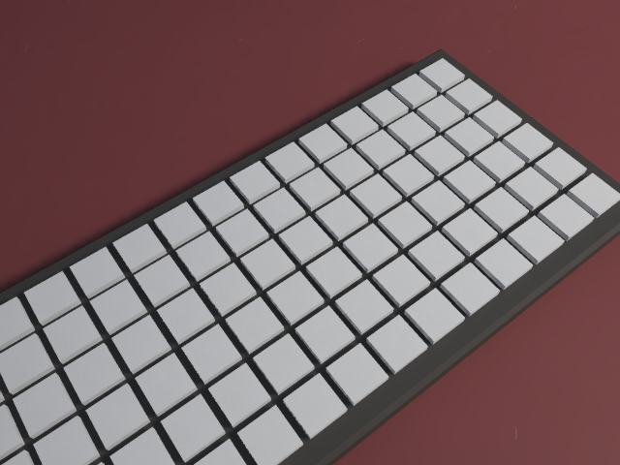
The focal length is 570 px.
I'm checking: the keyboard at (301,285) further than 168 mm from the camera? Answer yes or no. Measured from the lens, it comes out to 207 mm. yes
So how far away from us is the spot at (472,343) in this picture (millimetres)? 198 mm
